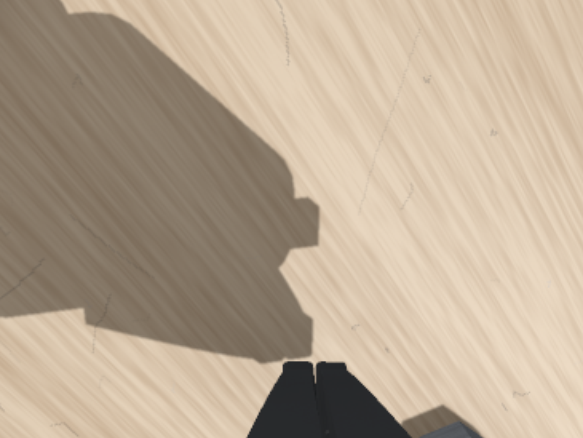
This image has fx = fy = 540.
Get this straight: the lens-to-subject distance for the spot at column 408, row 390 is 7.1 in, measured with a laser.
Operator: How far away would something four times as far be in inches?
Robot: 28.4
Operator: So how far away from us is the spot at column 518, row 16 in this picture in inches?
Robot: 5.9
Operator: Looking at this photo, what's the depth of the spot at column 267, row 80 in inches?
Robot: 5.7
